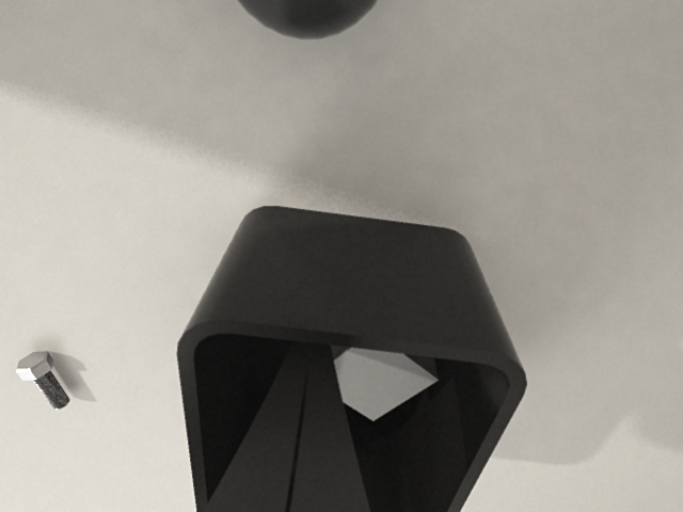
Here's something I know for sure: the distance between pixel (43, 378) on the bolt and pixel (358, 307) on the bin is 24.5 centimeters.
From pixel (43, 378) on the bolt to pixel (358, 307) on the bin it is 24.5 centimeters.
